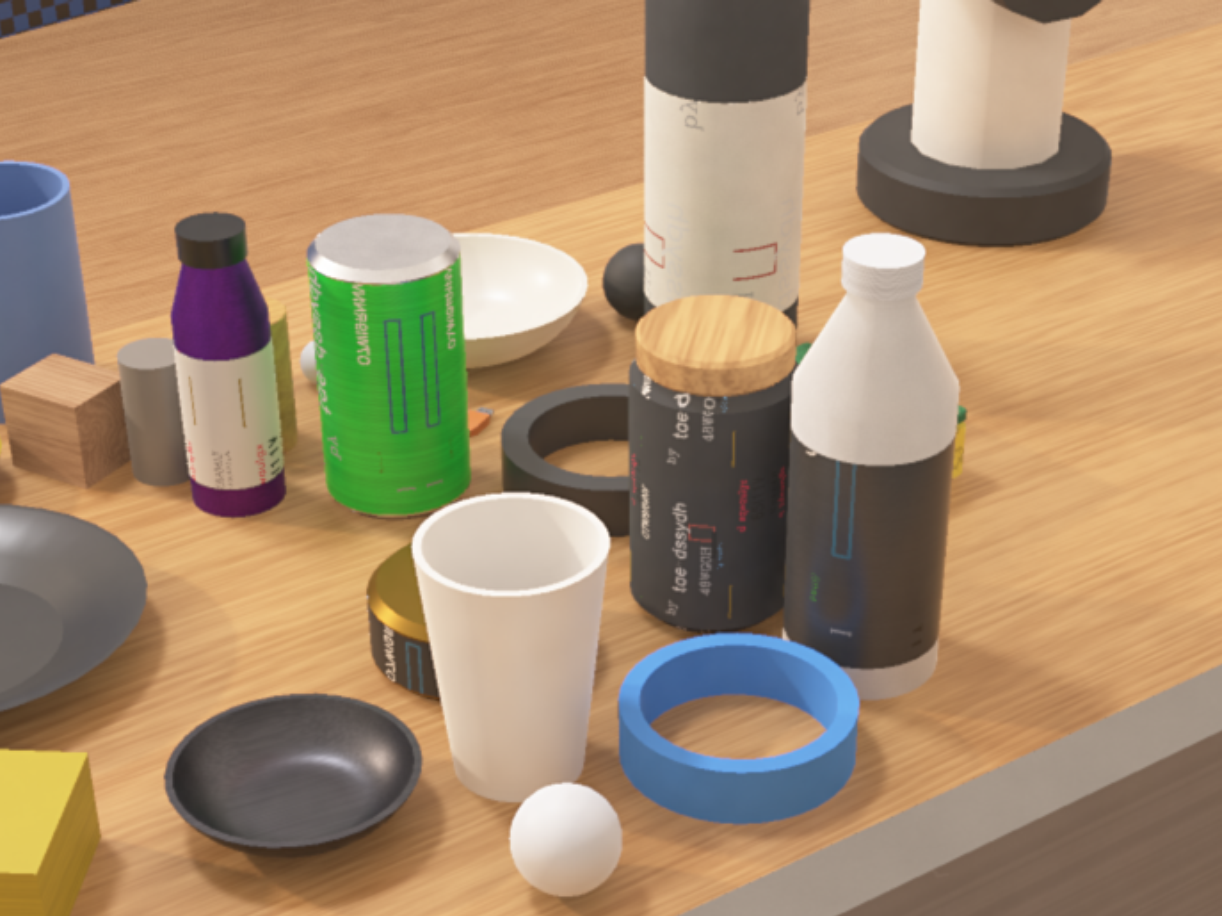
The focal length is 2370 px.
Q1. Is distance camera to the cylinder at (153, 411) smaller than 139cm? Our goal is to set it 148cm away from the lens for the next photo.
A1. yes

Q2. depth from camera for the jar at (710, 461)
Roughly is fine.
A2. 93cm

